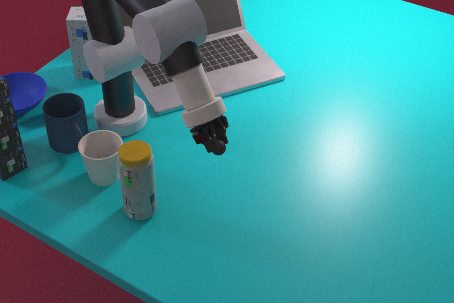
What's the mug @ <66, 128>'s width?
approx. 0.08 m

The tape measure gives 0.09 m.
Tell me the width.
0.09 m

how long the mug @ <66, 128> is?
approx. 0.14 m

